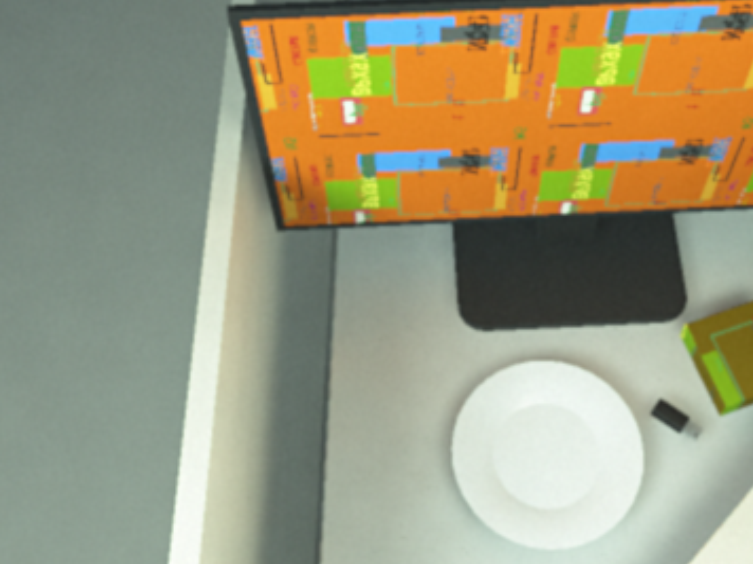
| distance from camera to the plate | 1.149 metres |
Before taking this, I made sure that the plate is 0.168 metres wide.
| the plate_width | 0.168 metres |
